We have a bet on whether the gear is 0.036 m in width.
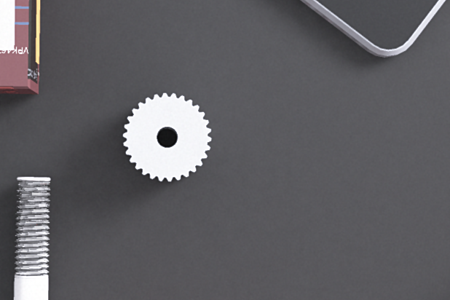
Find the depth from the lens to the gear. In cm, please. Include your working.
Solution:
True span ≈ 2.8 cm
Opposite edges: (124, 137), (209, 137)
Apparent span = 209 - 124 = 85 px
Focal length ≈ 1170 px
Distance = focal length · true span / apparent span = 1170 · 2.8 / 85 = 38.5 cm
